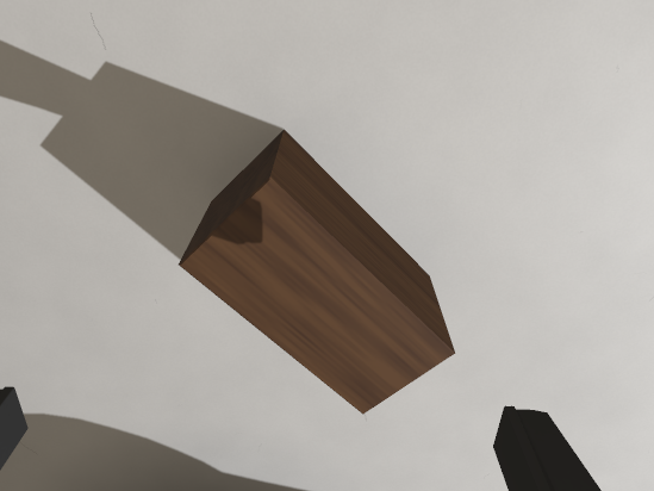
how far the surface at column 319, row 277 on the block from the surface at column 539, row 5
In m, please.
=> 0.098
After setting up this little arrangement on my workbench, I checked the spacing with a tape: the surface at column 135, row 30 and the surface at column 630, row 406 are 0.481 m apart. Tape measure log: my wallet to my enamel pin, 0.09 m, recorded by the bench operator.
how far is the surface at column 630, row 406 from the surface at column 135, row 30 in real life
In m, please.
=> 0.481
